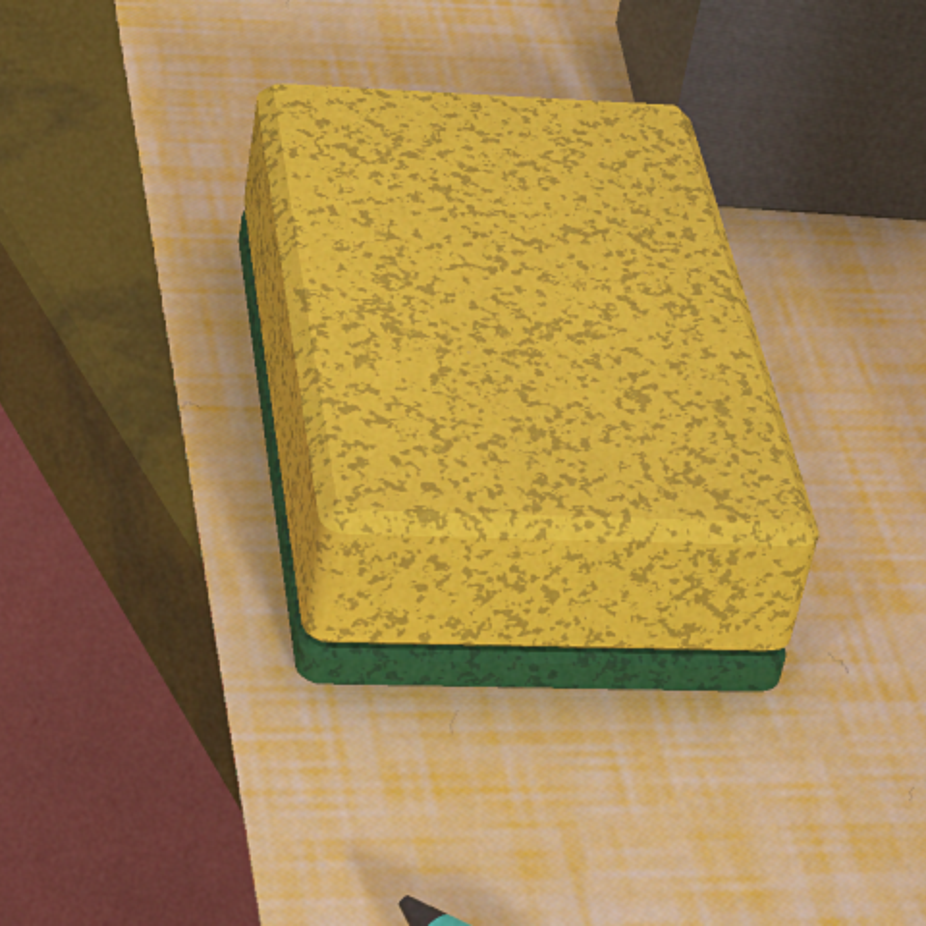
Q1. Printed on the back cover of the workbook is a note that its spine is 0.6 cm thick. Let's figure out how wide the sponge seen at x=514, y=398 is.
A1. ~7 cm.

